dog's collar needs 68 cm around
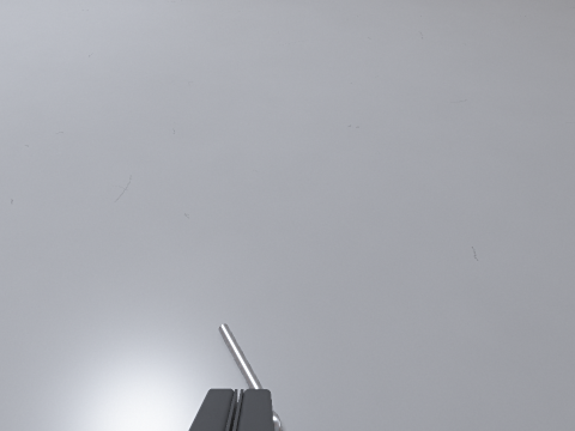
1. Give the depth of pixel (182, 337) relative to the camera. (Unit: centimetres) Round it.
14 cm
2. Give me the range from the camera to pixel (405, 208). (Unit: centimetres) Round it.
20 cm
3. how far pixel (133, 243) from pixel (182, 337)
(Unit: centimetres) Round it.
5 cm
